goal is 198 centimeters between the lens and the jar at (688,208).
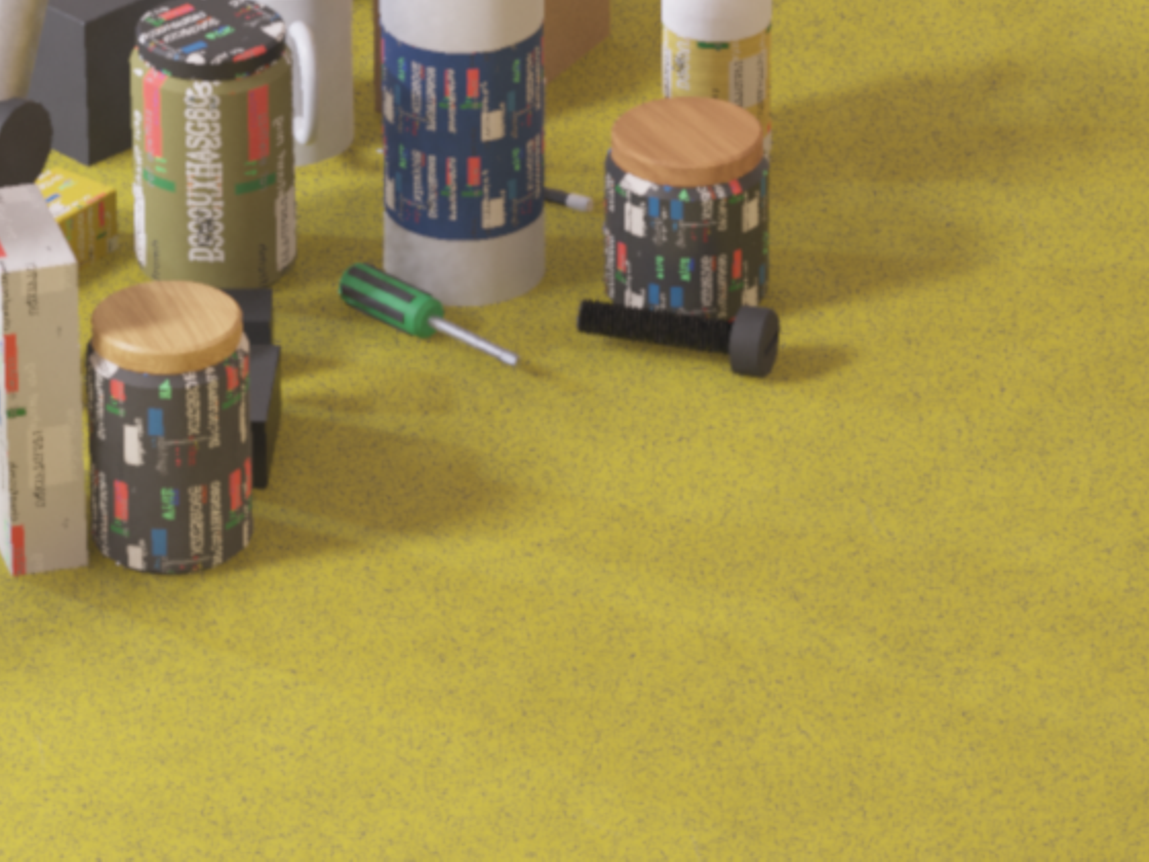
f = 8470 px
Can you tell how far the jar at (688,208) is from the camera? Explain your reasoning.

Real size ≈ 8.8 cm
Edge pixels: (606, 209), (768, 209)
Apparent size = 768 - 606 = 162 px
Distance from the camera = focal length * real size / apparent size = 8470 * 8.8 / 162 = 460.1 cm
